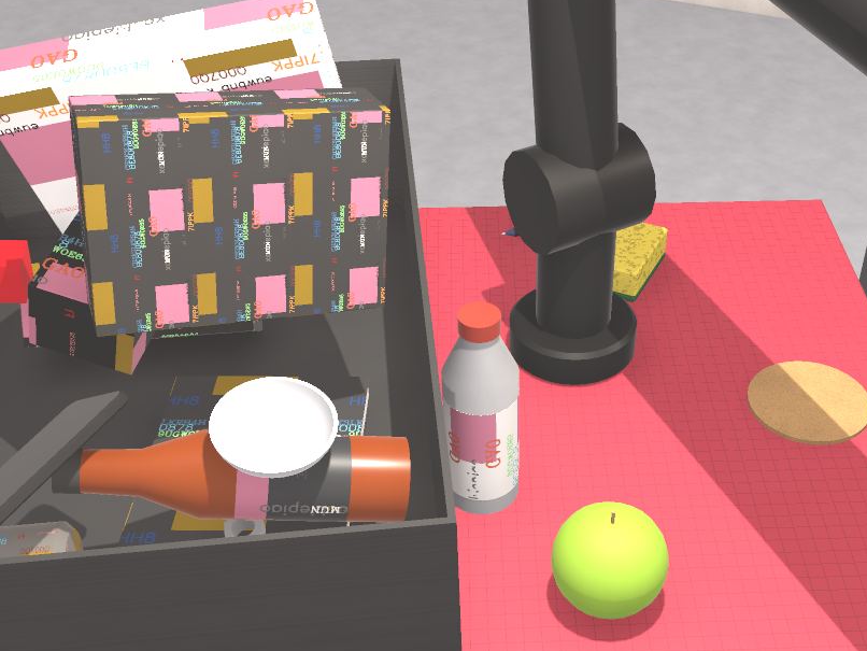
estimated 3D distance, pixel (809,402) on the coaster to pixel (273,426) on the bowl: 45 cm
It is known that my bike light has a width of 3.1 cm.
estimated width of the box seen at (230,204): 21 cm
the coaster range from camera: 99 cm
